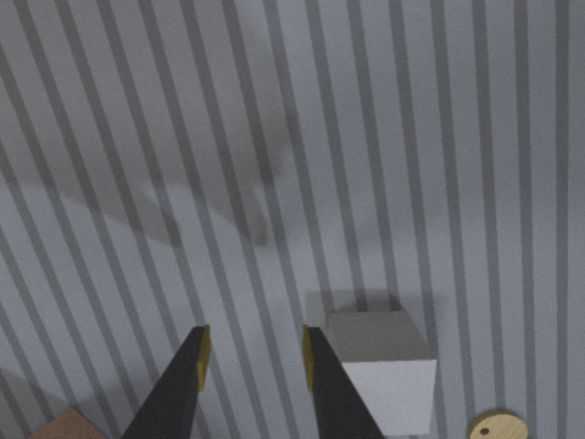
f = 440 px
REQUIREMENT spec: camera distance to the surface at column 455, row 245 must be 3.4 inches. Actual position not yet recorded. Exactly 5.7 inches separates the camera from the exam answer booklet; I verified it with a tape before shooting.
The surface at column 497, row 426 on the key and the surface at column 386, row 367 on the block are 3.3 inches apart.
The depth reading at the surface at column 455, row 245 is 6.7 inches.
